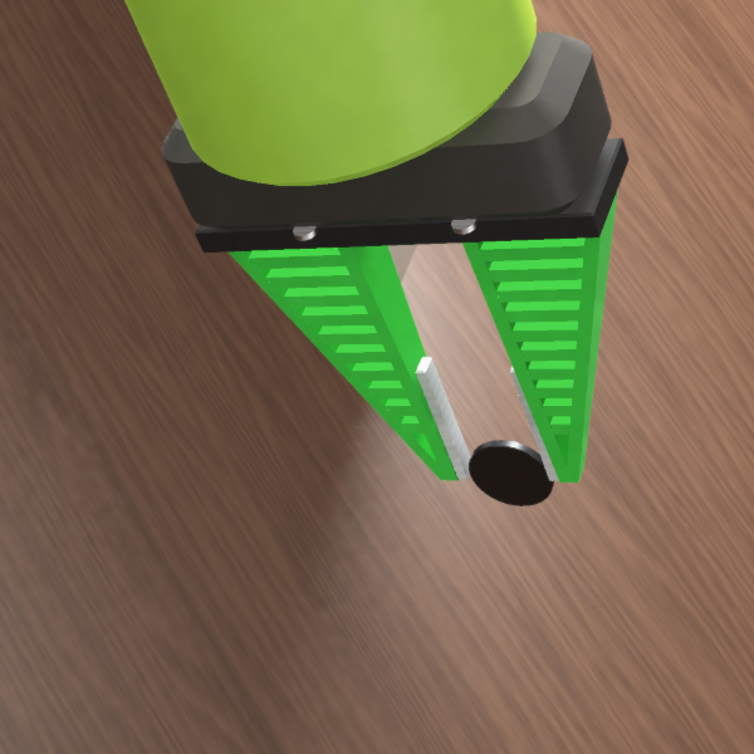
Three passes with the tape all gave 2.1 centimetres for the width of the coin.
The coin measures 2.1 centimetres across.
